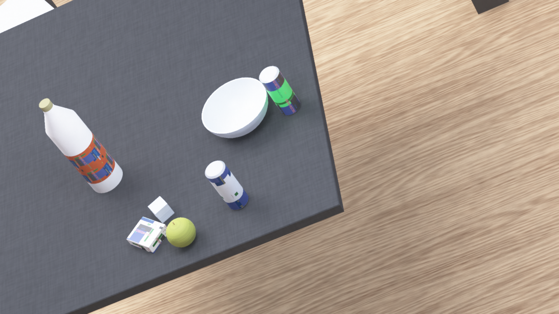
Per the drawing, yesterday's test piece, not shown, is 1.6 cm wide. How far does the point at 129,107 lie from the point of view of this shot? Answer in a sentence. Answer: It's about 416 cm away.
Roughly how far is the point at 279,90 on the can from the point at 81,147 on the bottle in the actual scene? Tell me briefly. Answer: ~51 cm
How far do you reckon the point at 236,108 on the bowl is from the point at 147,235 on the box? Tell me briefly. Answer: roughly 42 cm
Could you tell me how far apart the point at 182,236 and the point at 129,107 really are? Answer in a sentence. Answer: My estimate is 58 cm.
